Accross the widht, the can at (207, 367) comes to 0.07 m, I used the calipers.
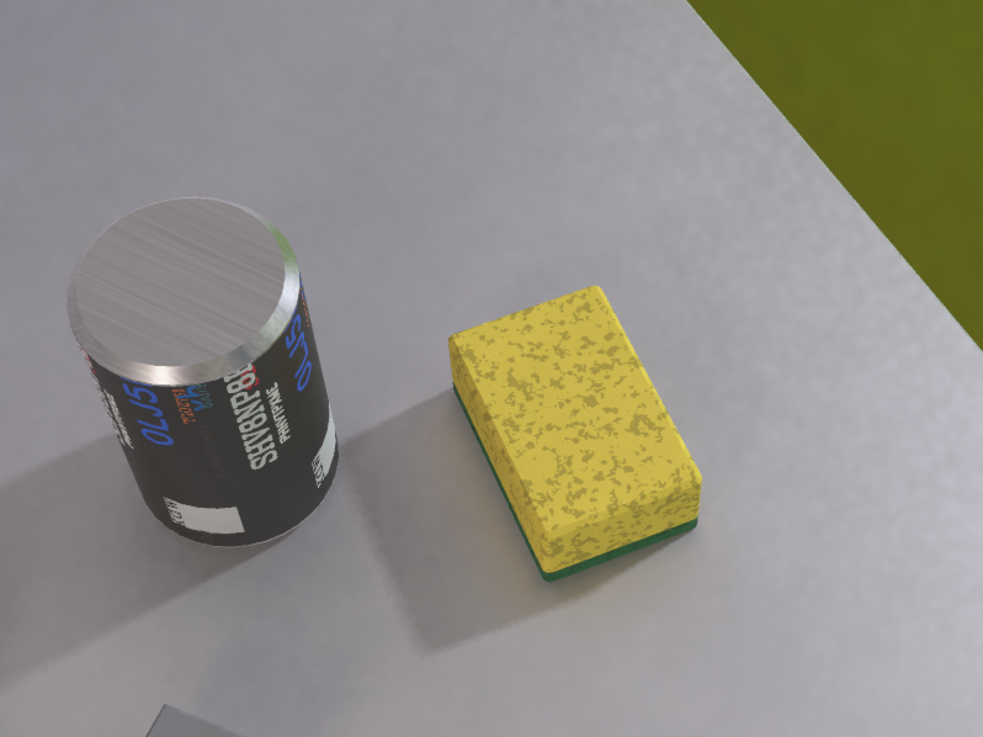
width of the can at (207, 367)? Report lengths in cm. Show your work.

Actual size = 7.0 cm, as given
There's nothing to calculate: the width is 7.0 cm.
